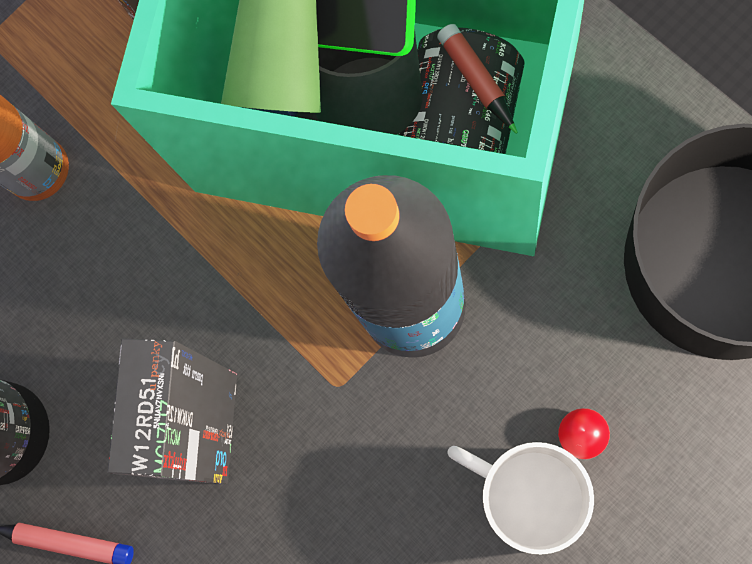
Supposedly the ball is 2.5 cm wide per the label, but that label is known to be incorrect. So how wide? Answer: 3.9 cm
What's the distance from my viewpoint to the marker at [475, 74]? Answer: 88 cm
